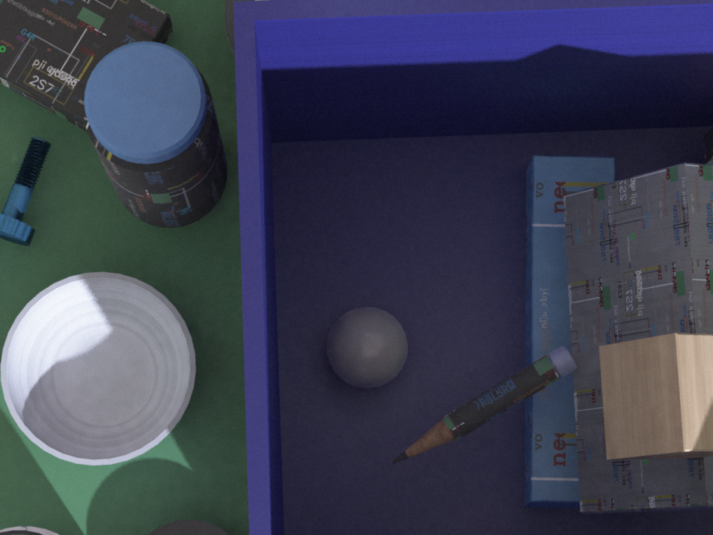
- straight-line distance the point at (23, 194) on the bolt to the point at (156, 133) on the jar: 16 cm
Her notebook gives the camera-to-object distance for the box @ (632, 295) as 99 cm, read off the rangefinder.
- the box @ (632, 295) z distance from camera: 99 cm
